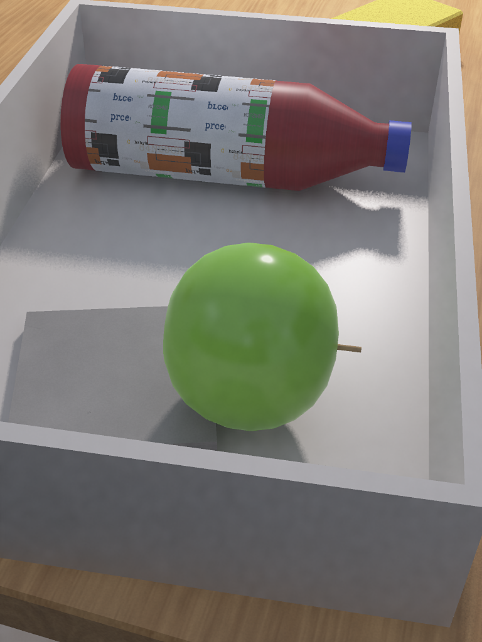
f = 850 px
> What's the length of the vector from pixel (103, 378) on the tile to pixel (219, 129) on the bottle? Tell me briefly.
17.7 cm
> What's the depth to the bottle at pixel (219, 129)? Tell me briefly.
Around 49.5 cm.
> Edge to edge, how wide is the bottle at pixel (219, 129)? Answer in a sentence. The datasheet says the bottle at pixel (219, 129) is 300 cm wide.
It looks closer to 6.3 cm, so I'd double-check that 300 cm.
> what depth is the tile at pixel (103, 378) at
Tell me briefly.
39.9 cm, roughly.
